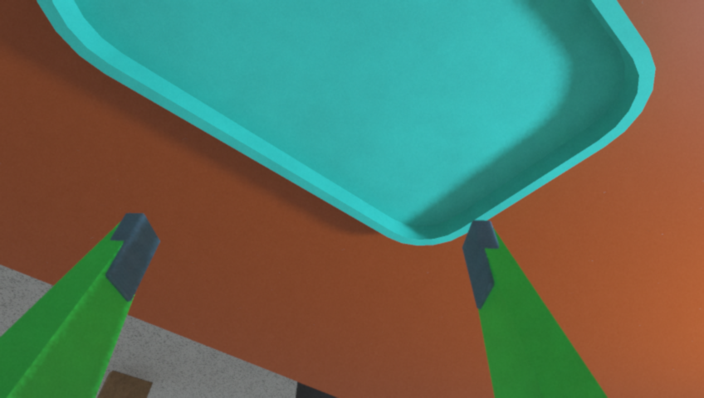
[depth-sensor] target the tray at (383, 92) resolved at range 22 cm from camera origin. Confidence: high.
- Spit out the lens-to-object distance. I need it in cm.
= 22
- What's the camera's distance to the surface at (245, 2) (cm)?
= 18.7
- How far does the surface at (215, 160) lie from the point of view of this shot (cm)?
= 26.3
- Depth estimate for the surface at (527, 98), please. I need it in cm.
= 22
